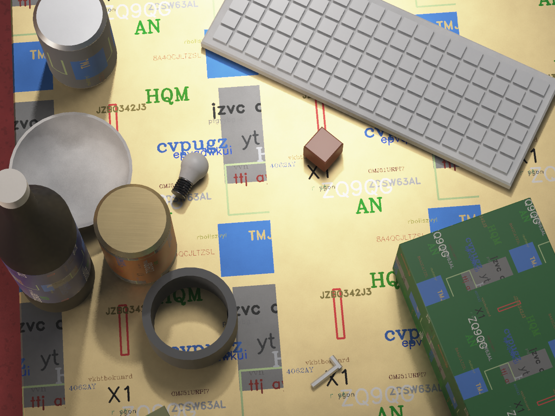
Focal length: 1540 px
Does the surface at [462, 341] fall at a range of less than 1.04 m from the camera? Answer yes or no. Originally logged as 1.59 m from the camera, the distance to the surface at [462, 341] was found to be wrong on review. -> no
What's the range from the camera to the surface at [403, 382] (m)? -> approximately 1.53 m
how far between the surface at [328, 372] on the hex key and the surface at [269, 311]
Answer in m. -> approximately 0.09 m
